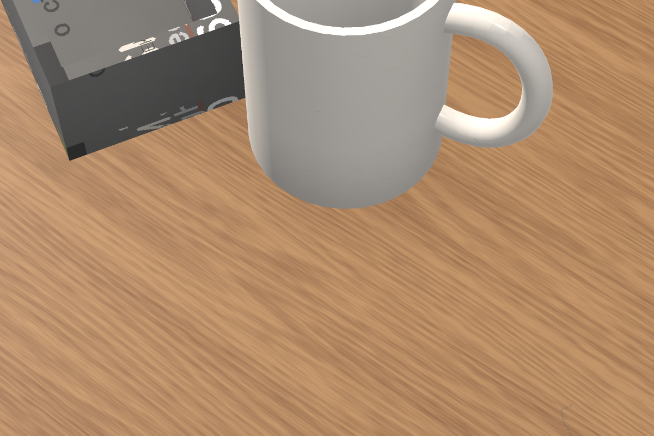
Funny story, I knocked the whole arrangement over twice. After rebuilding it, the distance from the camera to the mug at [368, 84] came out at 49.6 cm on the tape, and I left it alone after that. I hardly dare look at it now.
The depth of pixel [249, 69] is 52.3 cm.
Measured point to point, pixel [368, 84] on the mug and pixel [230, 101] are 9.8 cm apart.
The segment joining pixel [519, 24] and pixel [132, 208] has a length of 16.3 cm.
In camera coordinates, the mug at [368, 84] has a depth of 49.6 cm.
